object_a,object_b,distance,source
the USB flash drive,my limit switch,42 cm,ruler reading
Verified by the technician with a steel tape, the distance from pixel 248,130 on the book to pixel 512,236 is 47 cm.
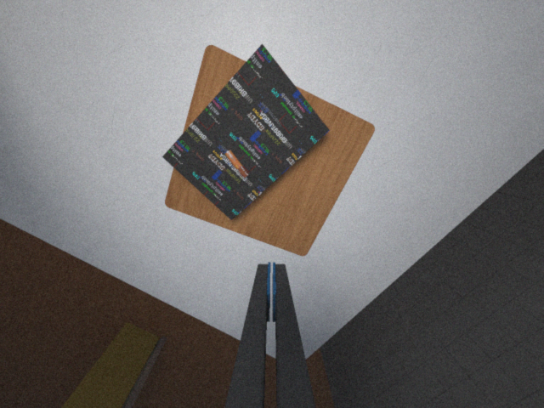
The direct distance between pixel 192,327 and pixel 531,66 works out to 150 cm.
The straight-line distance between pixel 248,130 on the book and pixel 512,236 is 47 cm.
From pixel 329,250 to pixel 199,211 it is 22 cm.
